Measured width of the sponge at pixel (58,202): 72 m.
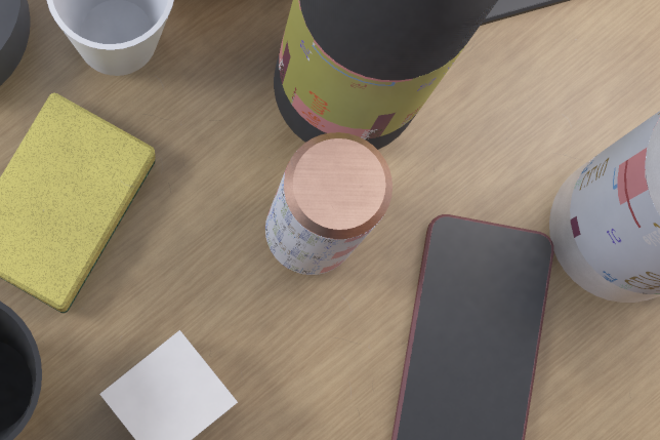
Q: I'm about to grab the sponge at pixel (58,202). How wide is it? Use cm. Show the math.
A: 72 m can't be right, so I'll go by the picture.
Distance: about 73.3 cm
Opposite edges: (4, 170), (112, 233)
Size in the image = sqrt((112 - 4)^2 + (233 - 170)^2) = 125 px
Focal length: about 1290 px
Actual size = distance * size in the image / focal length = 73.3 * 125 / 1290 = 7.1 cm
